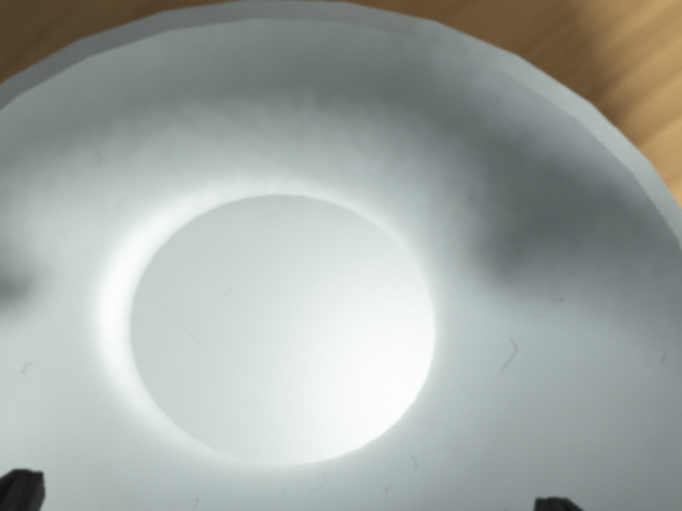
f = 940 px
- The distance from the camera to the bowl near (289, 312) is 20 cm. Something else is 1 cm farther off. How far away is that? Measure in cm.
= 21
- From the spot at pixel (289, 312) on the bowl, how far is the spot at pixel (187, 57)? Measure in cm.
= 6.8
